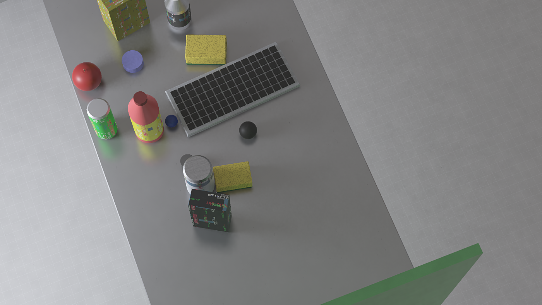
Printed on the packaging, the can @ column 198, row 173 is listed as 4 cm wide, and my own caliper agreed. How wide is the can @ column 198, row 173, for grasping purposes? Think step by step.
Real size = 4.0 cm (from the question)
There's nothing to calculate: the width is 4.0 cm.
